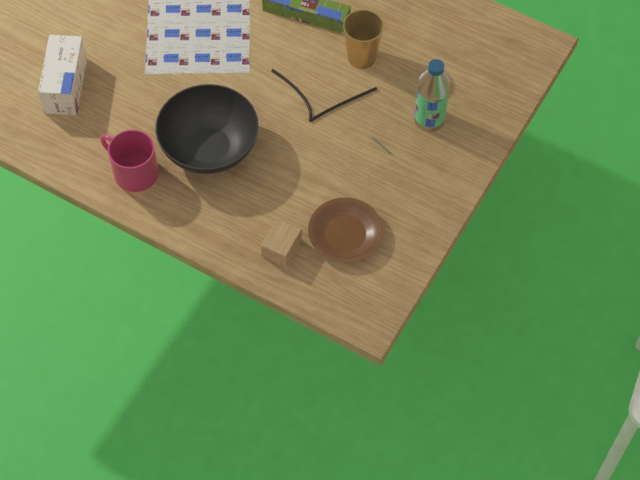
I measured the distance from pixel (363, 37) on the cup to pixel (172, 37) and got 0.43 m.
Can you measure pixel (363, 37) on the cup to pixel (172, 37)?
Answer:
0.43 m
